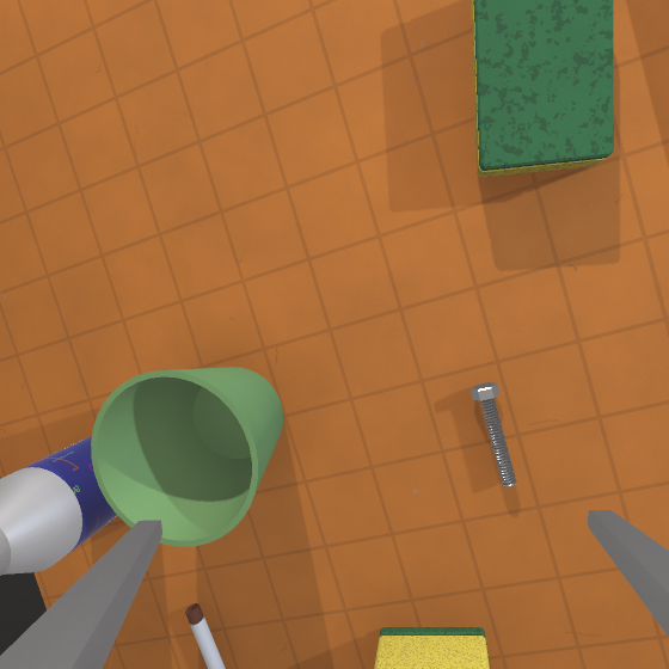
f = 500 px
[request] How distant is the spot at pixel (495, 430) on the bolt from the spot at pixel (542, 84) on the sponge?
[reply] 17.1 centimetres
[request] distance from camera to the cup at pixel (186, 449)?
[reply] 29.7 centimetres
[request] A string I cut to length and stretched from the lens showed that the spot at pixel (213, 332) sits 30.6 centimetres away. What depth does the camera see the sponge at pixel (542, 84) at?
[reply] 23.1 centimetres
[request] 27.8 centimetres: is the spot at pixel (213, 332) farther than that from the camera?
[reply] yes
